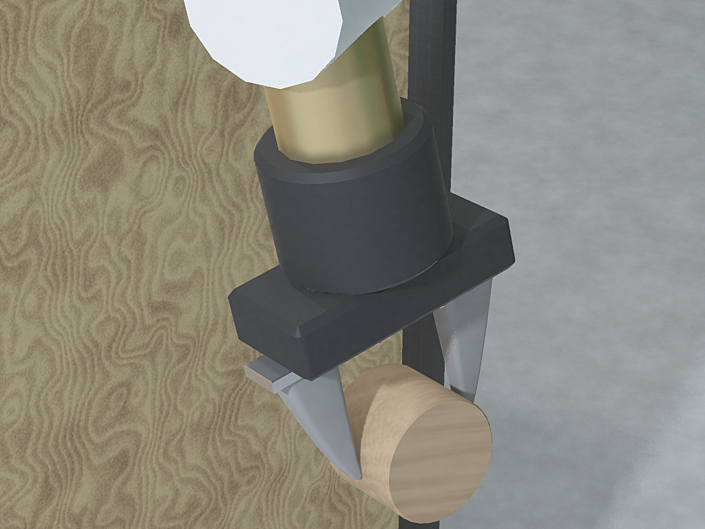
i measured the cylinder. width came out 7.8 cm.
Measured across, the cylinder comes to 7.8 cm.
